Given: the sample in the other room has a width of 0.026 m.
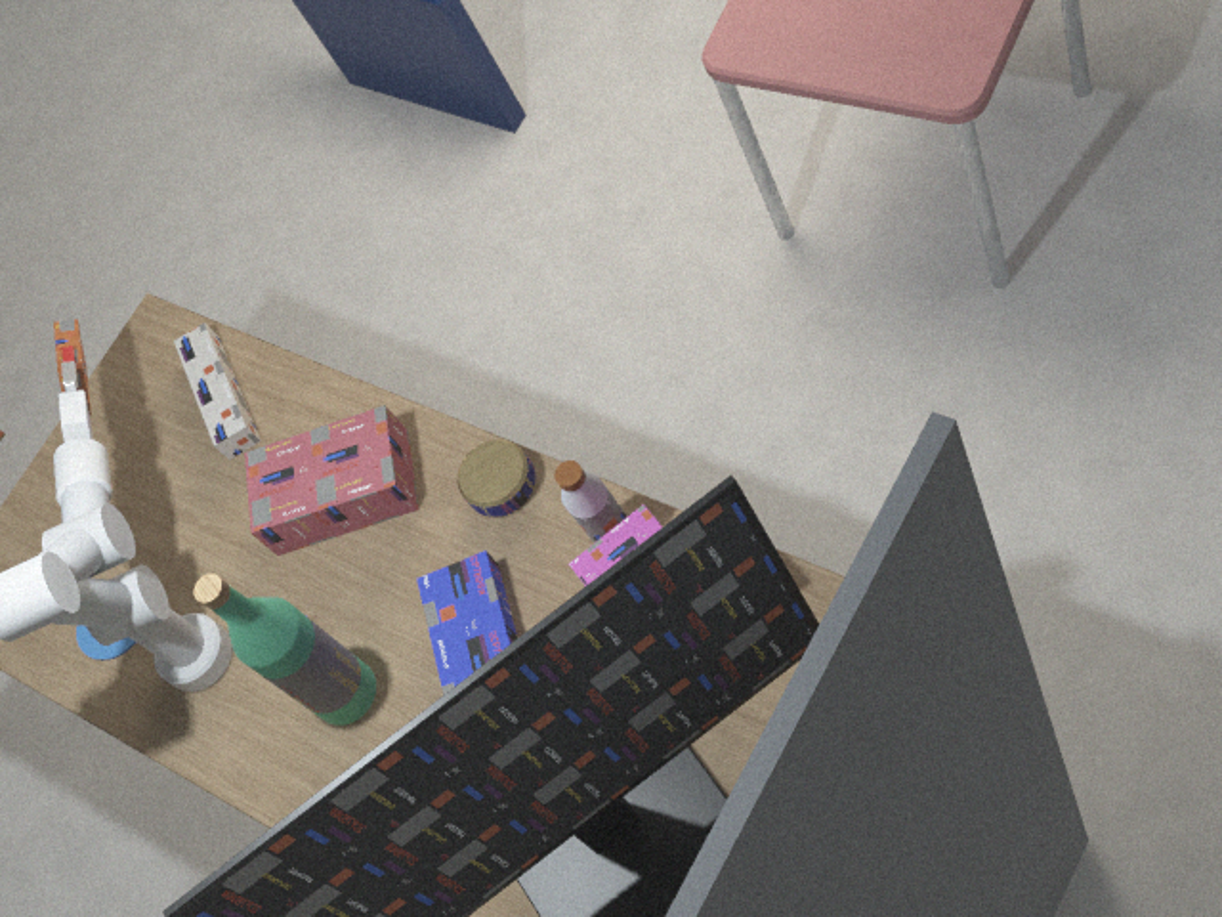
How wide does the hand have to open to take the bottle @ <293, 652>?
around 0.07 m
